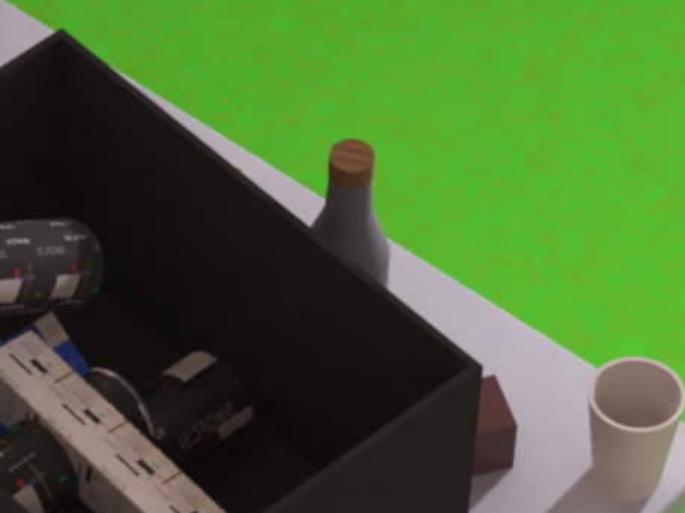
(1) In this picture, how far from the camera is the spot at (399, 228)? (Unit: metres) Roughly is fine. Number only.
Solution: 4.9
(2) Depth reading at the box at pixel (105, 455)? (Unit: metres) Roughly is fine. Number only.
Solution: 3.4
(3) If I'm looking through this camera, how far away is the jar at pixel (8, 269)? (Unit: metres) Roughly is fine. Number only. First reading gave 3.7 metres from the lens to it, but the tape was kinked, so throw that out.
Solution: 3.4
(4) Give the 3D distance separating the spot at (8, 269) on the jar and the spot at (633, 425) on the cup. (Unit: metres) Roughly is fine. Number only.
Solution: 0.5
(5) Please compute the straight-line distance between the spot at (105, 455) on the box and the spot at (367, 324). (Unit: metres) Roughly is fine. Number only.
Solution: 0.2
